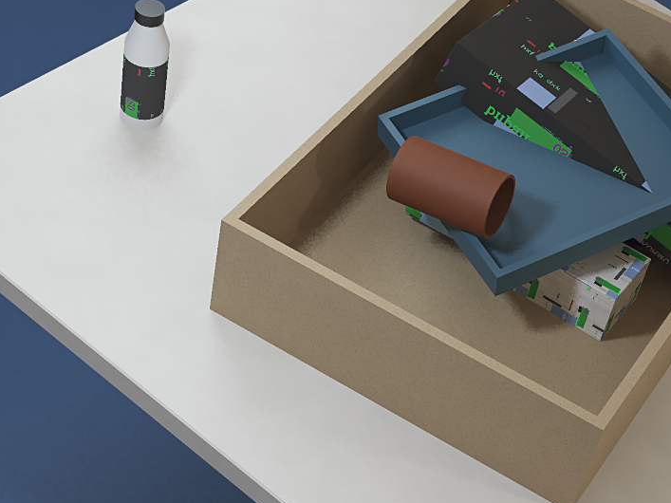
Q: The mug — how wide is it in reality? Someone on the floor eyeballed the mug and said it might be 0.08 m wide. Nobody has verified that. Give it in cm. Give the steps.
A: Distance from the camera: about 164.8 cm
Edge pixels: (437, 218), (463, 155)
Span in the image = sqrt((463 - 437)^2 + (218 - 155)^2) = 68 px
Focal length: about 1730 px
Actual span = distance from the camera * span in the image / focal length = 164.8 * 68 / 1730 = 6.5 cm
